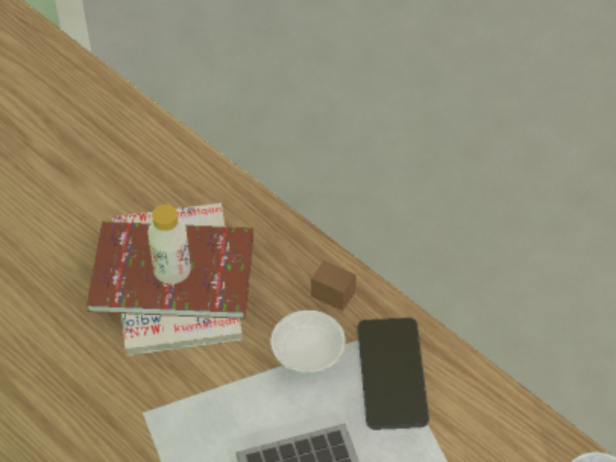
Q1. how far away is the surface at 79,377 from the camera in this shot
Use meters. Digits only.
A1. 1.64

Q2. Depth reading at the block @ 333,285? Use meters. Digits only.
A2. 1.68

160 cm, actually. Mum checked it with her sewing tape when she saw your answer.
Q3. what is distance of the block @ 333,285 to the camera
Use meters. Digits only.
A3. 1.6

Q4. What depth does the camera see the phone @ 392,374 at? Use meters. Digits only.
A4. 1.56

